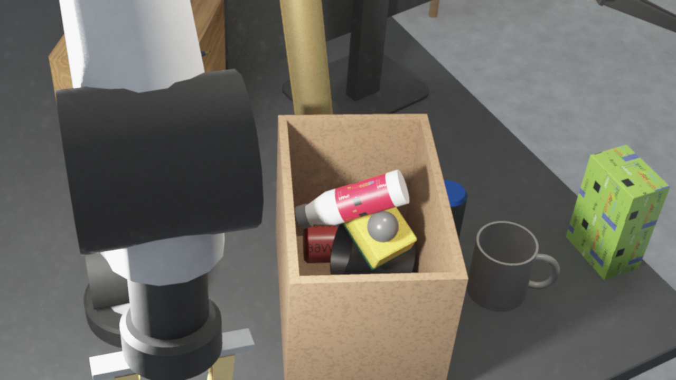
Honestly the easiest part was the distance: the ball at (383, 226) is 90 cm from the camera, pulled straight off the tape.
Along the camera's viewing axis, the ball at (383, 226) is 90 cm out.
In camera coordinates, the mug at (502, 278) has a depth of 97 cm.
